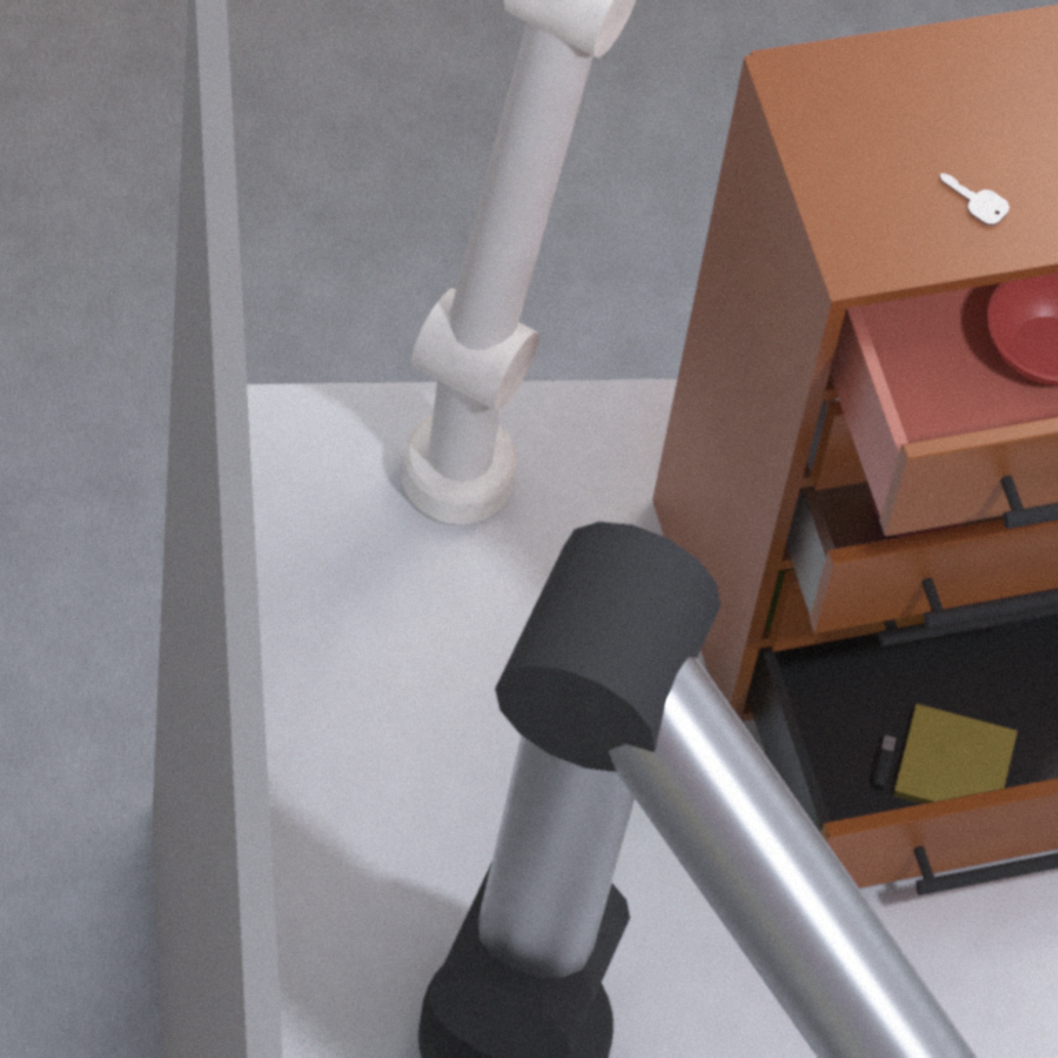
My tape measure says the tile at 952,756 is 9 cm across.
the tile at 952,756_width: 9 cm
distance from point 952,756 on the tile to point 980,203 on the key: 64 cm
